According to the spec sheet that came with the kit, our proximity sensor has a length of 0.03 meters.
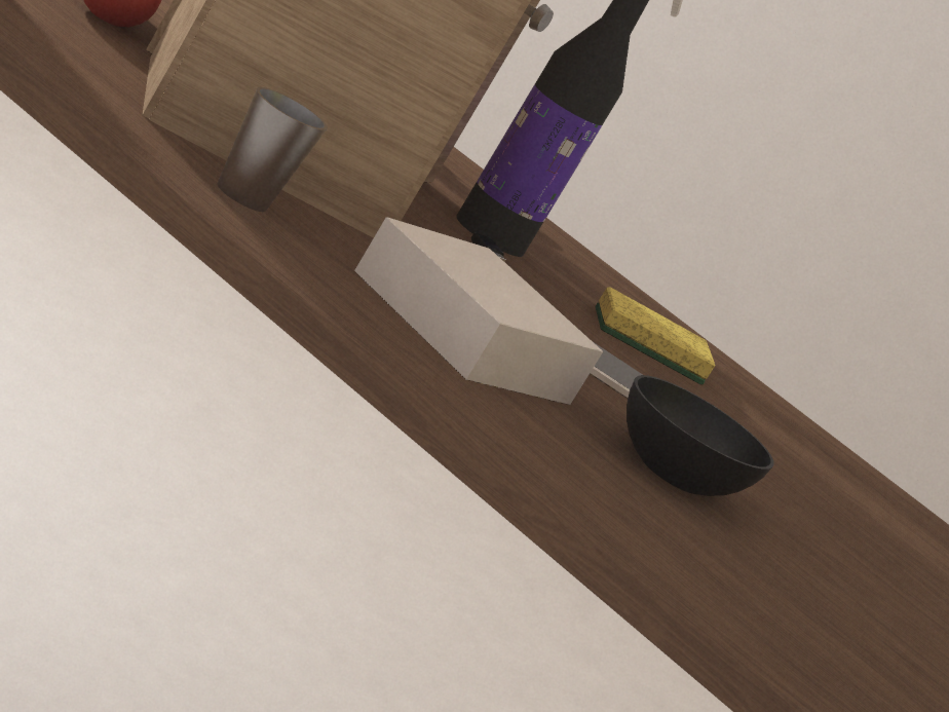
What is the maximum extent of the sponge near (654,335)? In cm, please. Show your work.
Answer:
Distance from the camera ≈ 236.9 cm
Edges: (596, 303), (713, 368)
Span in pixels = sqrt((713 - 596)^2 + (368 - 303)^2) = 134 px
Focal length ≈ 2510 px
True span = distance from the camera * span in pixels / focal length = 236.9 * 134 / 2510 = 12.6 cm
